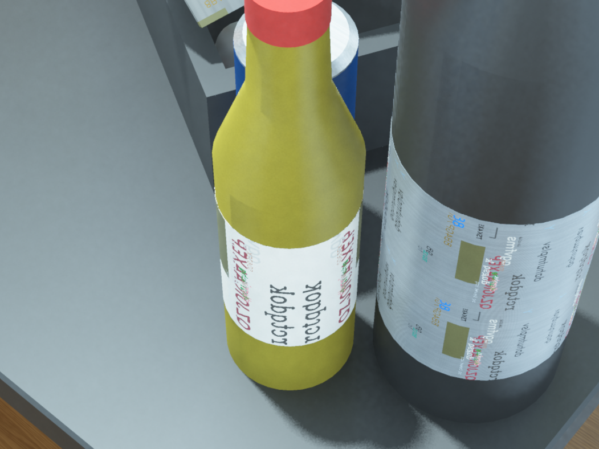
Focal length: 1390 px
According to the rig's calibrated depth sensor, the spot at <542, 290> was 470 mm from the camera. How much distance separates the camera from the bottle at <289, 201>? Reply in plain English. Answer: The depth is 452 mm.
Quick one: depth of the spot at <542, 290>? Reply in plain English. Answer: From what you told me, 470 mm.
